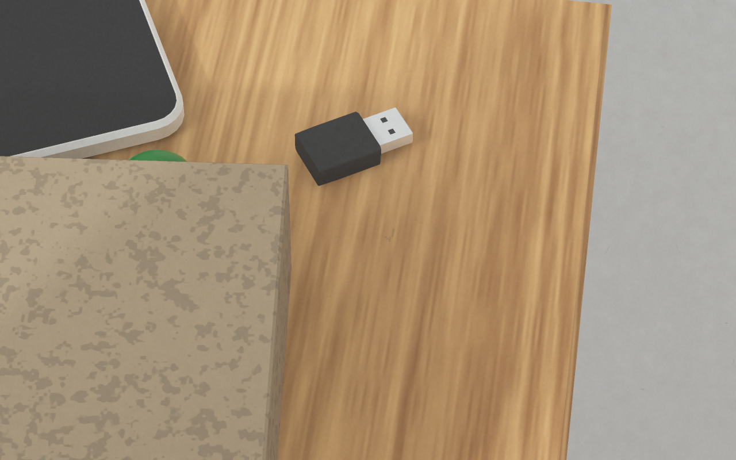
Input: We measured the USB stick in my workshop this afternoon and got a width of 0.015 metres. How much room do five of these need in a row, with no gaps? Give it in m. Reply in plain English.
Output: It works out to 0.075 m.
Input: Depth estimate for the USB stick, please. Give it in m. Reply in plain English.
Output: 0.558 m.
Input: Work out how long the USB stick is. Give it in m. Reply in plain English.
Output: 0.028 m.
